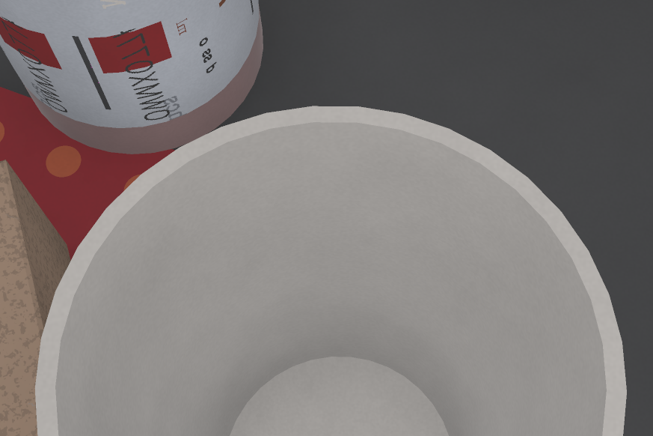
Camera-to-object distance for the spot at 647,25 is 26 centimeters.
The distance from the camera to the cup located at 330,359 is 22.4 centimeters.
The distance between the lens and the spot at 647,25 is 26 centimeters.
